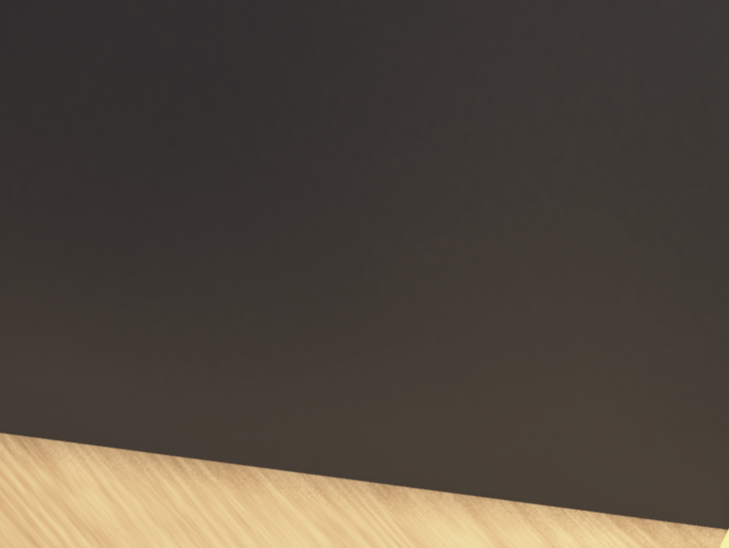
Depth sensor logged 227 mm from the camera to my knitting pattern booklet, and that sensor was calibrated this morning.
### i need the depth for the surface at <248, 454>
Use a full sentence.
Measured from the camera, the surface at <248, 454> is 1023 mm away.

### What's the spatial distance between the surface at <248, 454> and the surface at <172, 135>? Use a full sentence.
The surface at <248, 454> and the surface at <172, 135> are 122 mm apart.

